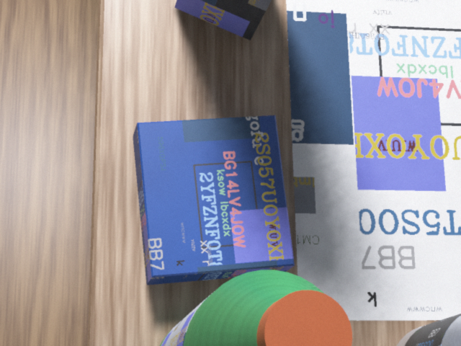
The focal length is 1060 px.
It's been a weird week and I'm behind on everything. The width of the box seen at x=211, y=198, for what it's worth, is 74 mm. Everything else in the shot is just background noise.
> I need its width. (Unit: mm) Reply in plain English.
The true width of the box seen at x=211, y=198 is 74 mm.
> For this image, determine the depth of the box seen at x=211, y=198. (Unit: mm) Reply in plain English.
The box seen at x=211, y=198 has a depth from the camera of 529 mm.
